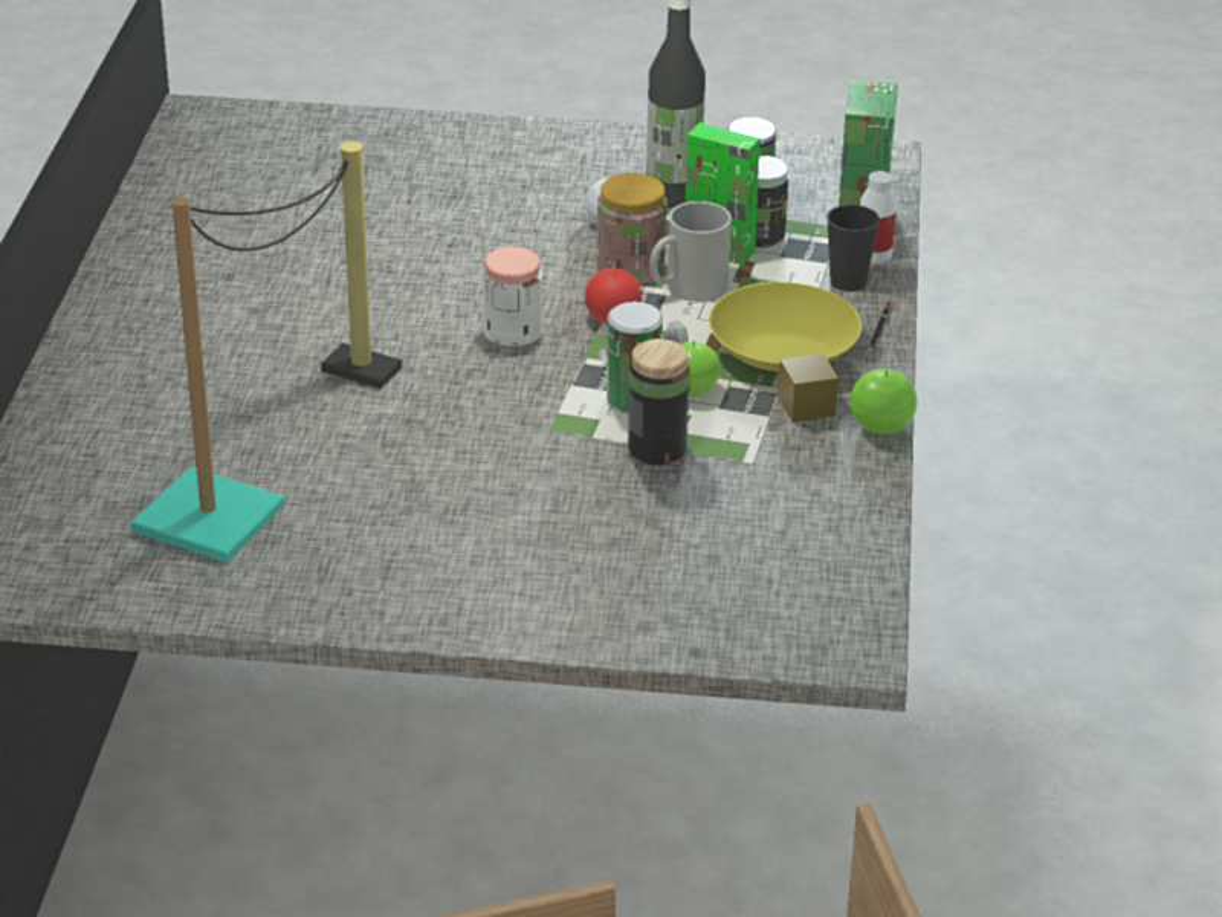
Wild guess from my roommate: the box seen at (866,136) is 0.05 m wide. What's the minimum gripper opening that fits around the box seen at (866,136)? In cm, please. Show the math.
Depth: about 354.0 cm
Edges: (844, 142), (893, 146)
Size in the image = sqrt((893 - 844)^2 + (146 - 142)^2) = 49 px
Focal length: about 2720 px
Actual size = depth * size in the image / focal length = 354.0 * 49 / 2720 = 6.4 cm
